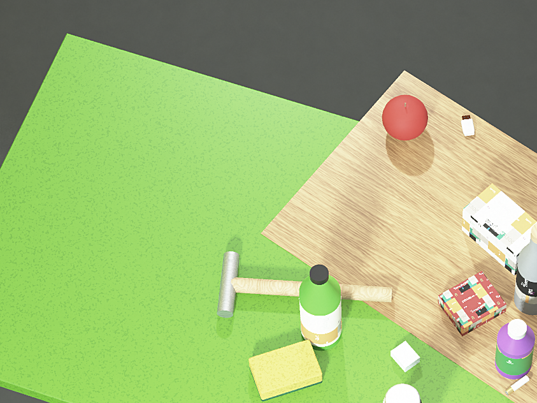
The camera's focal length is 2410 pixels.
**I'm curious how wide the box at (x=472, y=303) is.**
0.09 m

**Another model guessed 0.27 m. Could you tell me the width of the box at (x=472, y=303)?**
0.09 m

